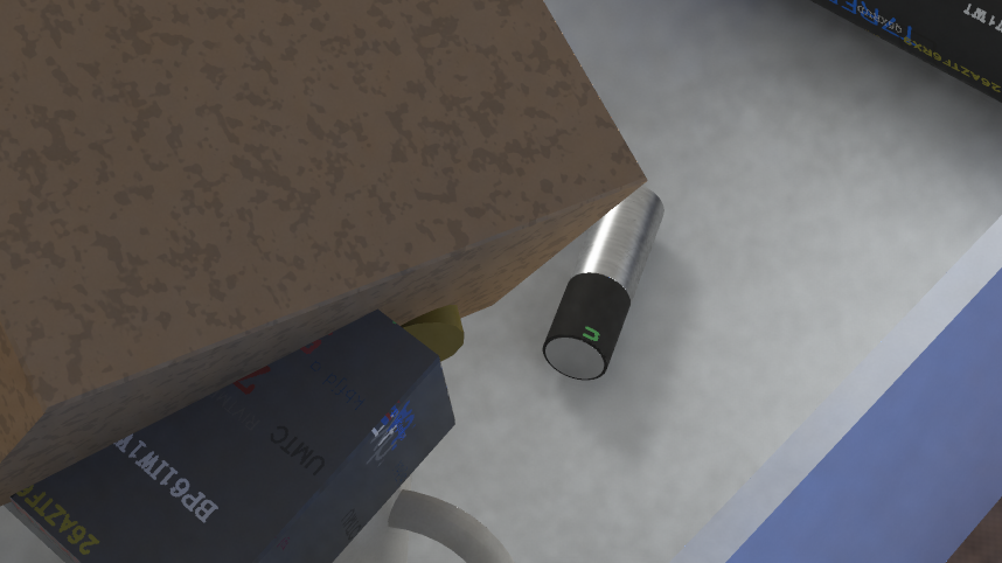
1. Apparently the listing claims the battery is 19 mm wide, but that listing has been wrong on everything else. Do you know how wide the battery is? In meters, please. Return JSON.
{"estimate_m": 0.02}
